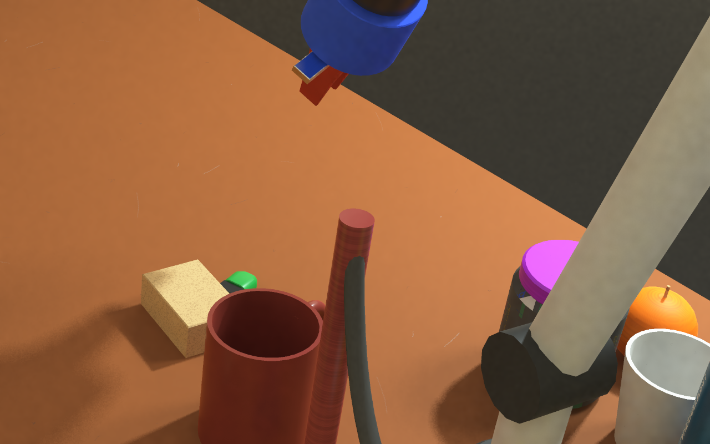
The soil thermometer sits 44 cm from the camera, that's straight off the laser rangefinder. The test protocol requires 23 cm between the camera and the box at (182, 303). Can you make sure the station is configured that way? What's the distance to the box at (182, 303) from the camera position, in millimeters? 864
